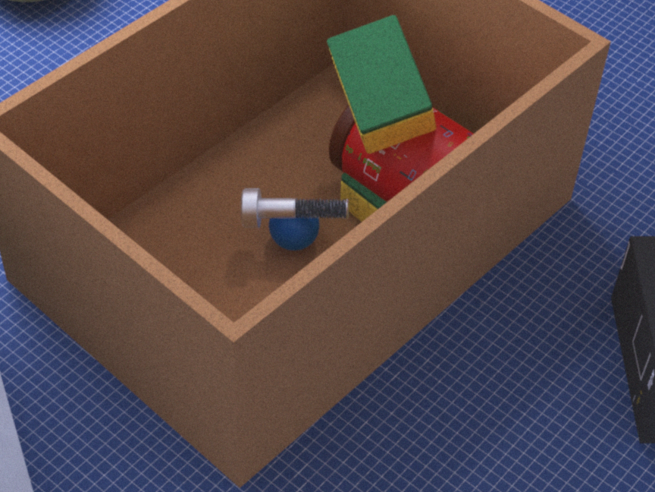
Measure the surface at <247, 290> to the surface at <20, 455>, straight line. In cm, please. 24.9 centimetres
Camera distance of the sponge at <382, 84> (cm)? 98.3 centimetres
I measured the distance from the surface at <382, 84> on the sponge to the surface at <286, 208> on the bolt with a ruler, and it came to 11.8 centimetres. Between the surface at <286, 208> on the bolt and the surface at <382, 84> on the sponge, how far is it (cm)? 11.8 centimetres
